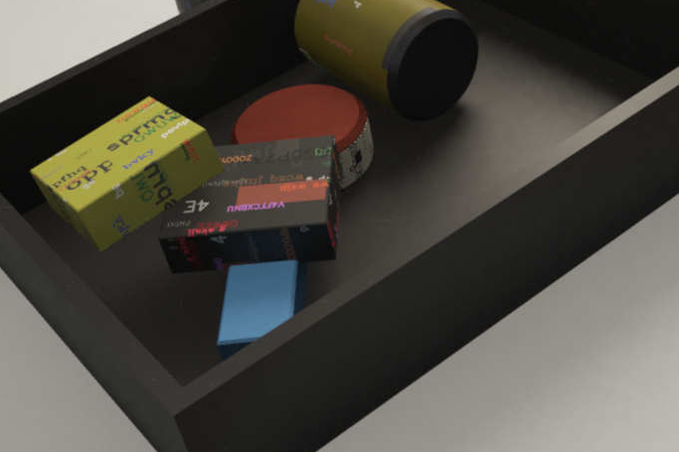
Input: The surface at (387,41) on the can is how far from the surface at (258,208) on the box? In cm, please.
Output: 15 centimeters
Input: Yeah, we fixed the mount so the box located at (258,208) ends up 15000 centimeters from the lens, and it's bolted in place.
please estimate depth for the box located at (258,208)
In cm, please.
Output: About 61.7 centimeters, going by the photo. Is 15000 centimeters a typo?
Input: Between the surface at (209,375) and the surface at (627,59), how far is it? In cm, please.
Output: 38.4 centimeters
